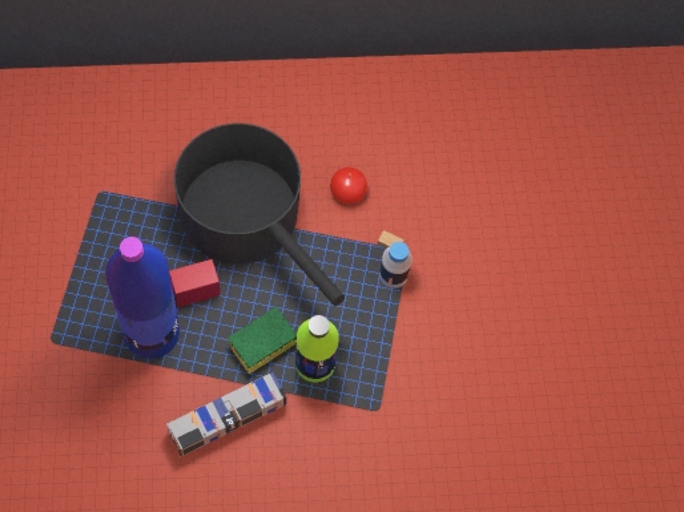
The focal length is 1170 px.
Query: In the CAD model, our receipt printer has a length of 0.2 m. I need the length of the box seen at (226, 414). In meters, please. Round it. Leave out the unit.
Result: 0.2
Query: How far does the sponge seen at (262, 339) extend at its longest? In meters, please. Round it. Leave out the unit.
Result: 0.1
